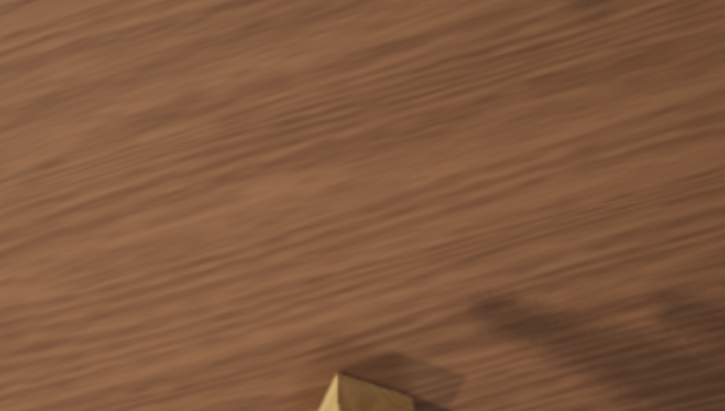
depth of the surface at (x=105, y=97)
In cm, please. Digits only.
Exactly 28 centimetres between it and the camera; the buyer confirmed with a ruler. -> 28
